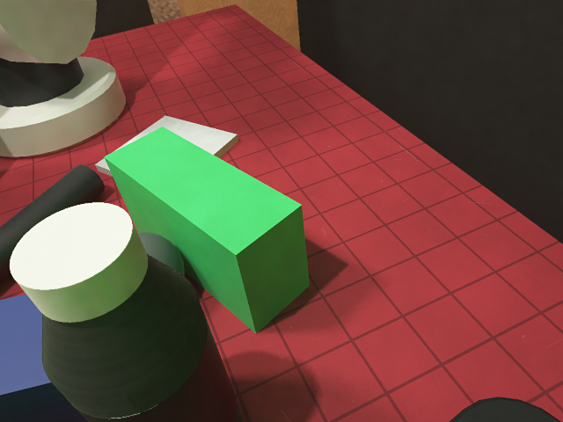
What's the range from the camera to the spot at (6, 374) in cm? 16.3 centimeters
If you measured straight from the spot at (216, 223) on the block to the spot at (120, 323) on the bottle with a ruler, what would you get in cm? 8.8 centimeters
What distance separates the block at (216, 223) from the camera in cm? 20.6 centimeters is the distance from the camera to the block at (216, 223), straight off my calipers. 20.6 centimeters
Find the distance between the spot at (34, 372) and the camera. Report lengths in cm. 17.1 centimeters
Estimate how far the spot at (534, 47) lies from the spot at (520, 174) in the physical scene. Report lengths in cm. 11.5 centimeters
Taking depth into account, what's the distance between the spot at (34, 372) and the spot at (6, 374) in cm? 1.1 centimeters
